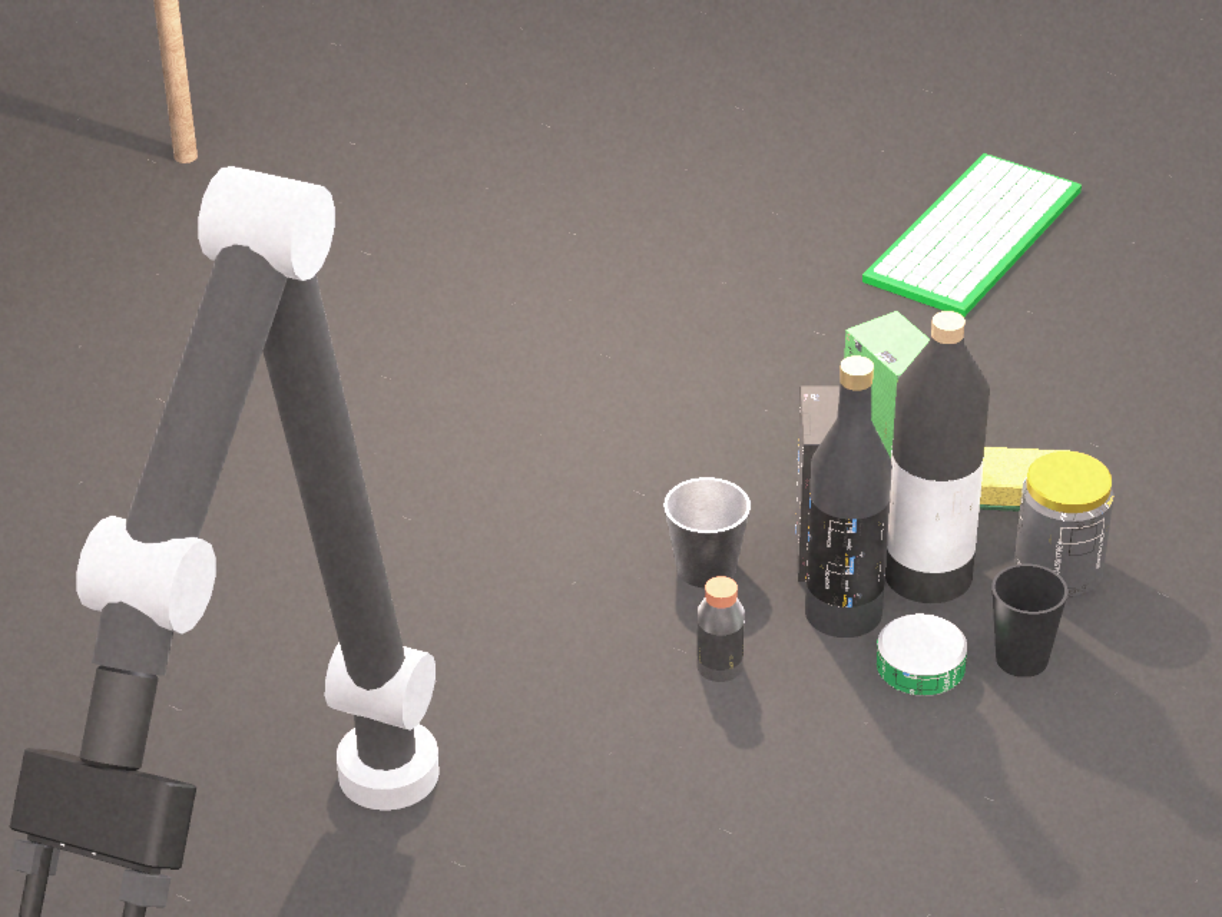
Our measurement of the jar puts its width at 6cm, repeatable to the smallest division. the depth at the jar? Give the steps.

Real size = 6.0 cm (as stated)
Opposite edges: (1018, 518), (1108, 528)
Size in pixels = sqrt((1108 - 1018)^2 + (528 - 518)^2) = 91 px
Focal length: about 2750 px
Distance from the camera = focal length * real size / size in pixels = 2750 * 6.0 / 91 = 181.3 cm
